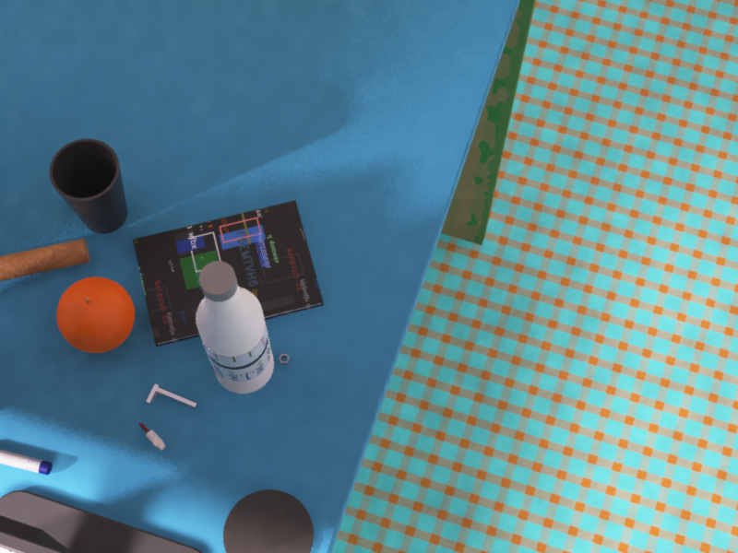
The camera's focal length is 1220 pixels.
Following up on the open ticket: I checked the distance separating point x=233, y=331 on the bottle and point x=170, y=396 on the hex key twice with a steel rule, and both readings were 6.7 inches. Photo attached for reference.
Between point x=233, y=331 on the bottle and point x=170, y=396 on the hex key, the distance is 6.7 inches.
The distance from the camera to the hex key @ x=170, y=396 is 47 inches.
